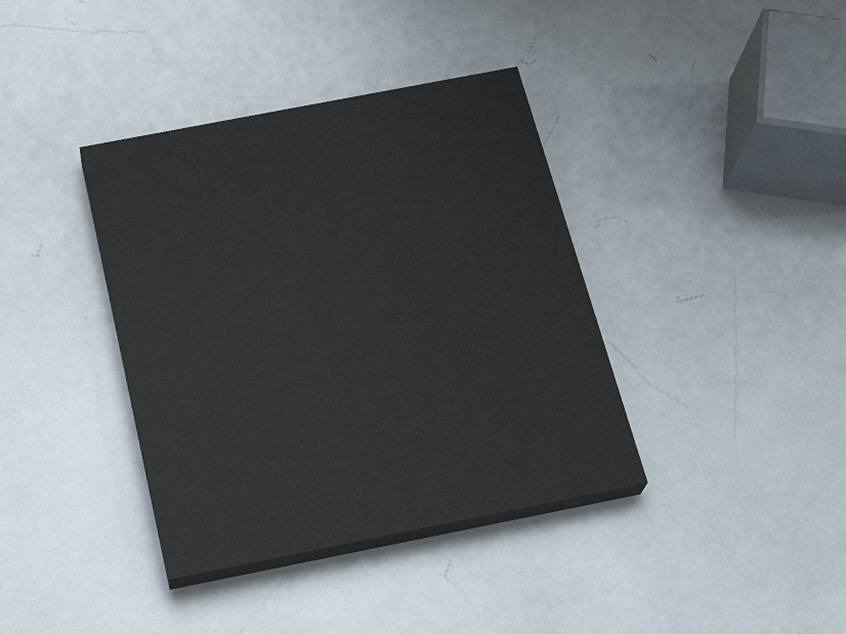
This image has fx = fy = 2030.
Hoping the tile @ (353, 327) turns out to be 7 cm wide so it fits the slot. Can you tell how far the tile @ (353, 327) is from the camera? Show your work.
Actual size ≈ 10.0 cm
Opposite edges: (124, 368), (581, 275)
Size in pixels = √((581 − 124)² + (368 − 275)²) = 466 px
Distance = focal length × actual size ÷ size in pixels = 2030 × 10.0 ÷ 466 = 43.6 cm
